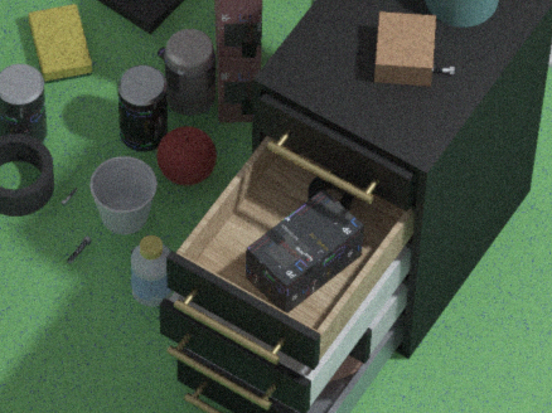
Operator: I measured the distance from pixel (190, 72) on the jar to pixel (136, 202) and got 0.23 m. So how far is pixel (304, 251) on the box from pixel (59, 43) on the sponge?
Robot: I get 0.85 m.
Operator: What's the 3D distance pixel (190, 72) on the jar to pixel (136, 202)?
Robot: I'll go with the given 0.23 m.
